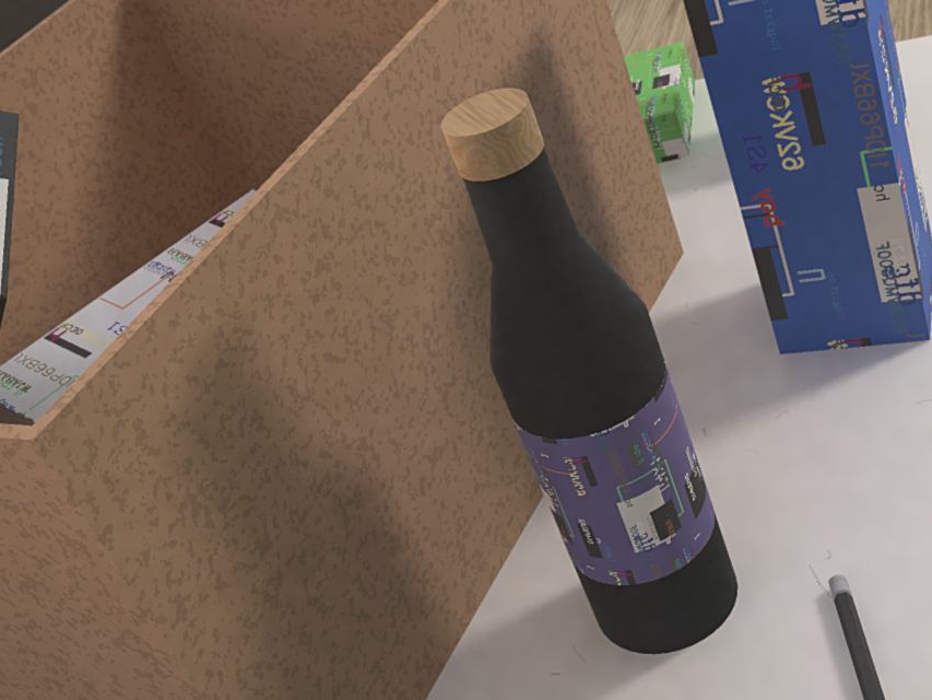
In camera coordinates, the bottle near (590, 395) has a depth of 48.6 cm.
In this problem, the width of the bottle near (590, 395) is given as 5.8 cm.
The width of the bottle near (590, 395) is 5.8 cm.
